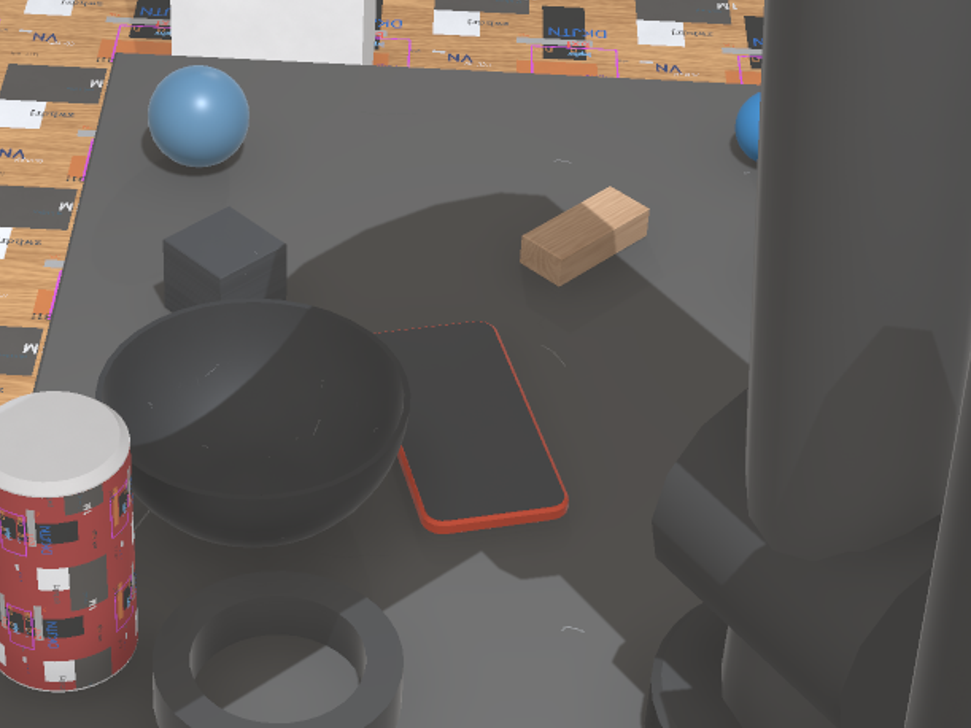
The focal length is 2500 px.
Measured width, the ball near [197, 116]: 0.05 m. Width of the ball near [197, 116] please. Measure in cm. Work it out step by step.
Real size ≈ 5.0 cm, as given
Answer: 5.0 cm
